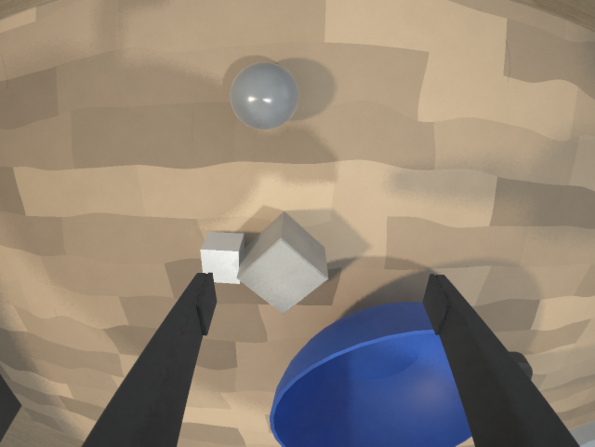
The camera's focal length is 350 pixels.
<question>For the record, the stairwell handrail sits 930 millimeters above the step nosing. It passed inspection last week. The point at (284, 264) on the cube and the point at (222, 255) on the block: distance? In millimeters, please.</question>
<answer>45 millimeters</answer>
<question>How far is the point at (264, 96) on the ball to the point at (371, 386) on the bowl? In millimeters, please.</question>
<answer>282 millimeters</answer>
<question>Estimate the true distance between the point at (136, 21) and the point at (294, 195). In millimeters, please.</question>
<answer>162 millimeters</answer>
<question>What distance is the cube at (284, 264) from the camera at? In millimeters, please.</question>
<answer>213 millimeters</answer>
